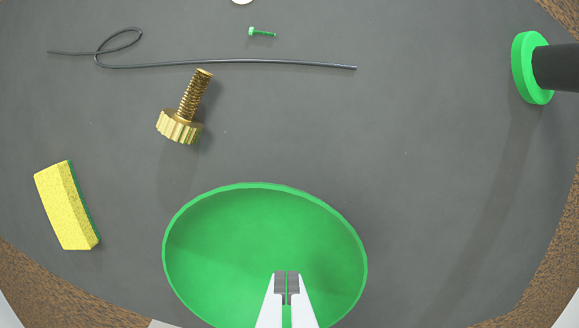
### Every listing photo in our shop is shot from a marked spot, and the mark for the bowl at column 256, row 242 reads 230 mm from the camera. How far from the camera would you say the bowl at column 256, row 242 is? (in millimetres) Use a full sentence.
In camera coordinates, the bowl at column 256, row 242 has a depth of 230 mm.

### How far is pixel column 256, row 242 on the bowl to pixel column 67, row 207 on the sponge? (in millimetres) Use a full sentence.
The vector from pixel column 256, row 242 on the bowl to pixel column 67, row 207 on the sponge has a length of 237 mm.

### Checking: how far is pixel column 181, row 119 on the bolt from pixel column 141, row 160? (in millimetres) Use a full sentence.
The vector from pixel column 181, row 119 on the bolt to pixel column 141, row 160 has a length of 80 mm.

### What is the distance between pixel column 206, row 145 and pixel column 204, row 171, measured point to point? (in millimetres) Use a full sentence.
The distance from pixel column 206, row 145 to pixel column 204, row 171 is 25 mm.

